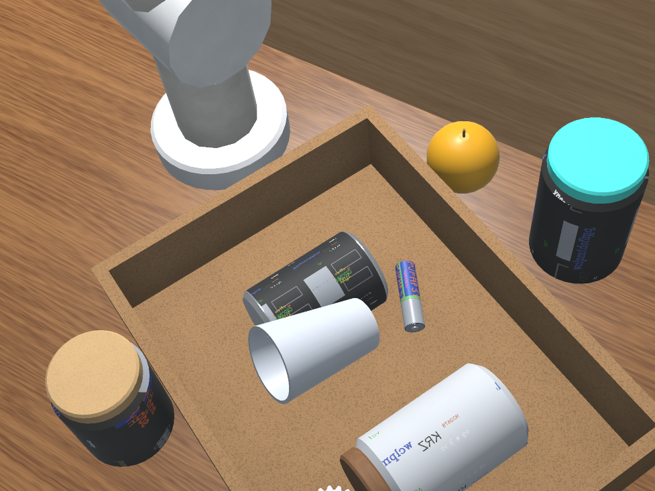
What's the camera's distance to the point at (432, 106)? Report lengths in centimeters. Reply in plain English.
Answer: The point at (432, 106) sits 132.8 cm from the camera.
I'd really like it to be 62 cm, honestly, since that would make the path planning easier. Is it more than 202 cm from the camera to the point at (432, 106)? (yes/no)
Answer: No.
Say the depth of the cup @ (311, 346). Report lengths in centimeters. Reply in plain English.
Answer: The depth at the cup @ (311, 346) is 72.1 cm.
